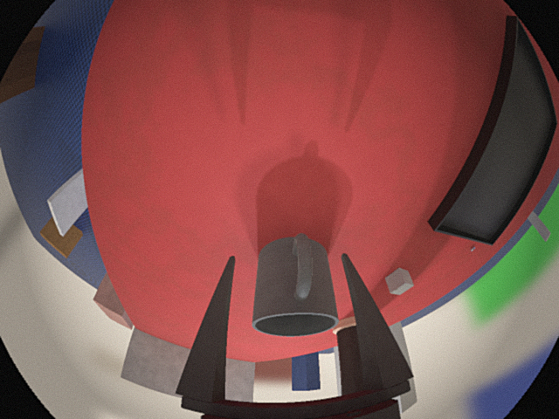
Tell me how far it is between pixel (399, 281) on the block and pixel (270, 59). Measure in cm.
Around 29 centimeters, point to point.
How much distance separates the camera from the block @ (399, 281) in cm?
It's 21.9 centimeters away.
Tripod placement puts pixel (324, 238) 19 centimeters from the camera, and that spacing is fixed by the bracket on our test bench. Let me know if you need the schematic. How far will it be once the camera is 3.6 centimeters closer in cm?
It works out to 15.4 centimeters.
